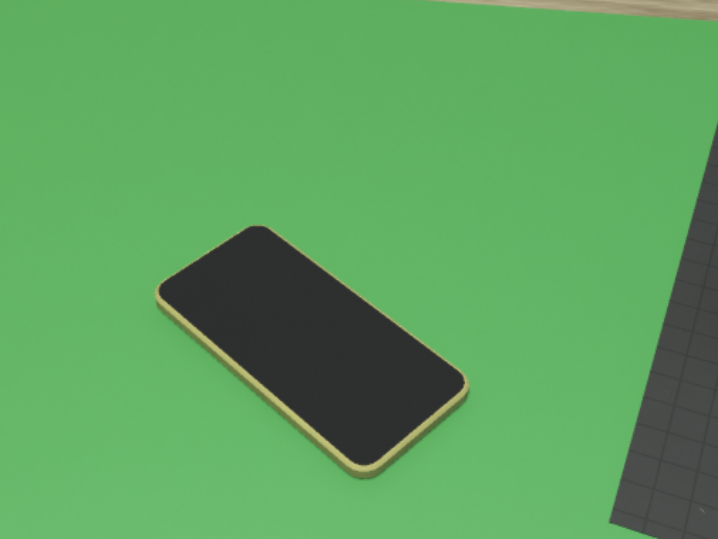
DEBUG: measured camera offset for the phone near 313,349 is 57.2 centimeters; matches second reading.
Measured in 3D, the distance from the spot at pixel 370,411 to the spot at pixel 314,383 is 3.3 centimeters.
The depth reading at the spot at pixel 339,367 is 56.4 centimeters.
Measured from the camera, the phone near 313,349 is 57.2 centimeters away.
